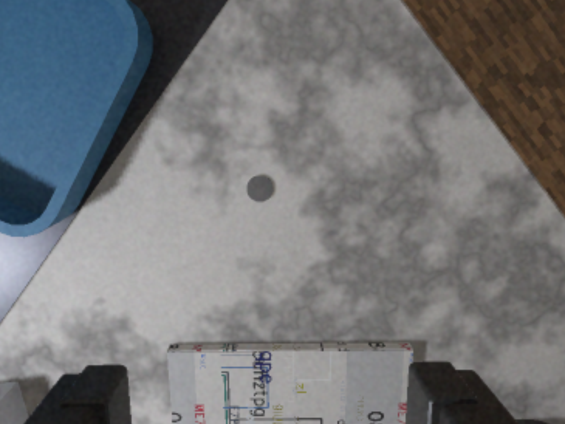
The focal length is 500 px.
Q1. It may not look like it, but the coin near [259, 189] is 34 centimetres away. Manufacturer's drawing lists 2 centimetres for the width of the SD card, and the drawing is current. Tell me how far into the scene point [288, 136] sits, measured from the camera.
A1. 33.5 centimetres

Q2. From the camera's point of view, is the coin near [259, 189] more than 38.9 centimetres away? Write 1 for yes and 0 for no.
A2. 0

